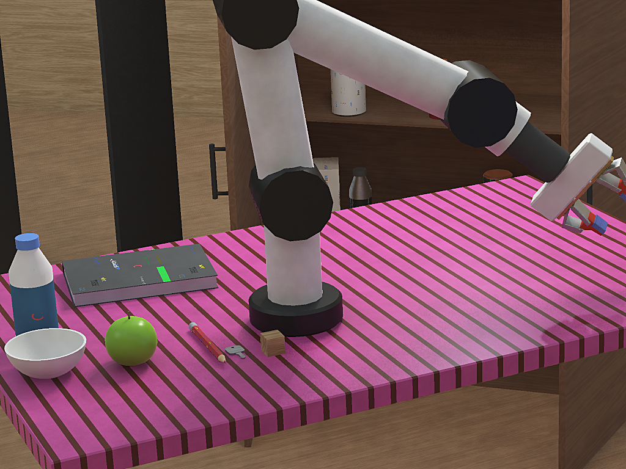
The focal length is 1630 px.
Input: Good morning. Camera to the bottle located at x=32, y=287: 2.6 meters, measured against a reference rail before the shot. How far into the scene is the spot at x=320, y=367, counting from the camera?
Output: approximately 2.53 meters
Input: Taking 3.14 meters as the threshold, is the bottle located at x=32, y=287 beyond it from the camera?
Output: no
